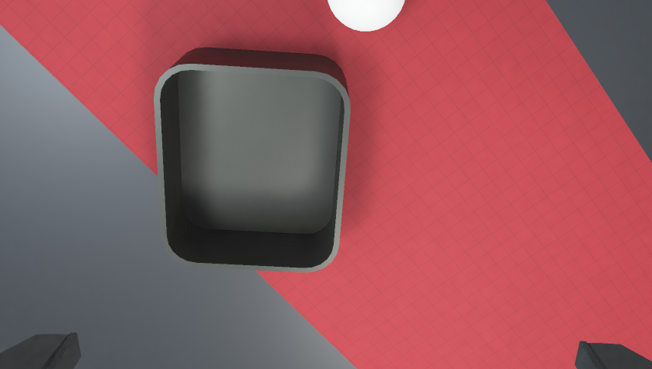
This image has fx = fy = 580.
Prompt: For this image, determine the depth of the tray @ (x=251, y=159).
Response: About 33.7 centimetres.

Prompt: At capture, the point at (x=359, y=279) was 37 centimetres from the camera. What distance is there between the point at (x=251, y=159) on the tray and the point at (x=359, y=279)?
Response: I get 10.5 centimetres.

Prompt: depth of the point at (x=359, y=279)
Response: Using the given value, 37 centimetres.

